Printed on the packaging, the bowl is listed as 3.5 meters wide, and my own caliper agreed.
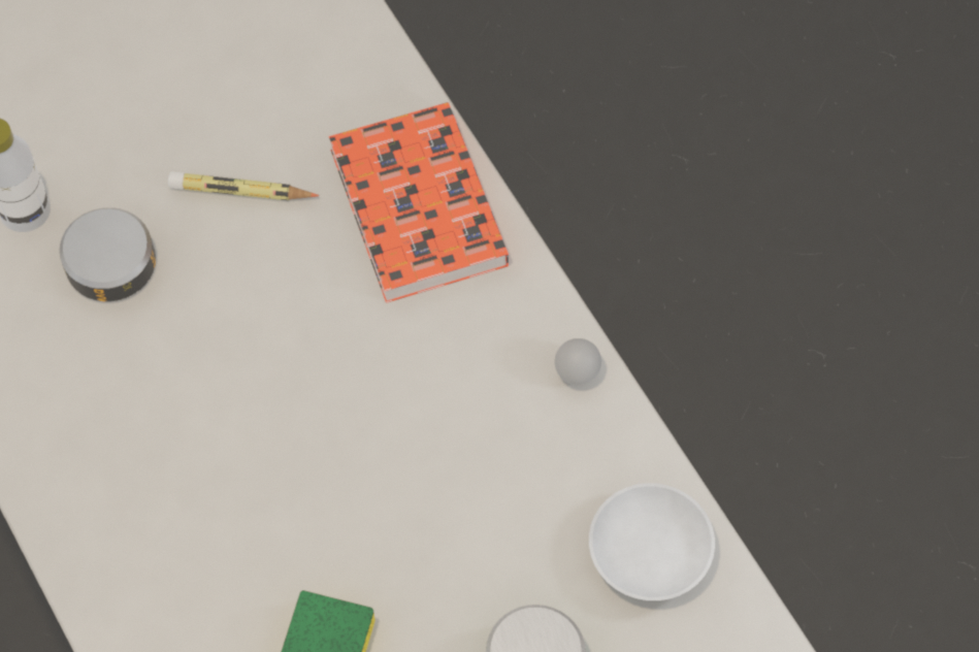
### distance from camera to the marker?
1.97 meters

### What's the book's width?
0.12 meters

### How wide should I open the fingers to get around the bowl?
Roughly 0.11 meters. The 3.5 meters figure must have the wrong number or unit.

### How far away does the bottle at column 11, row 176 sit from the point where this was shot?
1.88 meters

